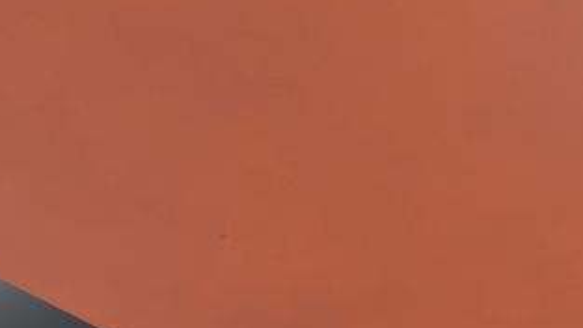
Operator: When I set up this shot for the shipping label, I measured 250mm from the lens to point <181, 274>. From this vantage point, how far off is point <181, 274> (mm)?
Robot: 250
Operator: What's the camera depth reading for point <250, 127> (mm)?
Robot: 229
